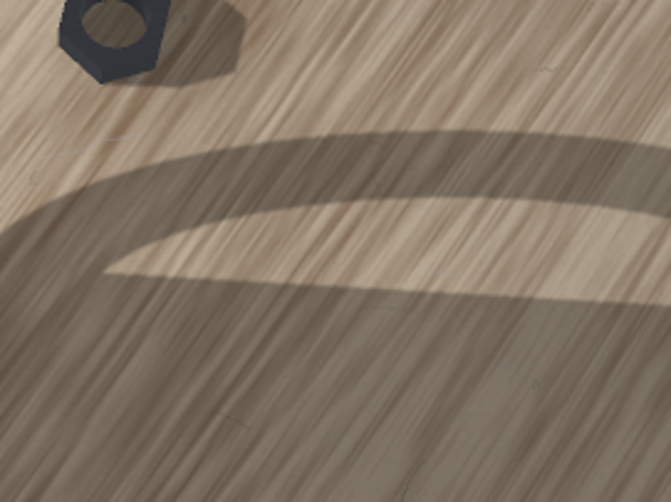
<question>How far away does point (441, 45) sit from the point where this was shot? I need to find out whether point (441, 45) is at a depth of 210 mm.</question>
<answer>~227 mm.</answer>
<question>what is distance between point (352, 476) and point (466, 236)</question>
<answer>~44 mm.</answer>
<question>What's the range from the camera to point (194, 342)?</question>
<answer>~211 mm.</answer>
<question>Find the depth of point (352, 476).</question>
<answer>~213 mm.</answer>
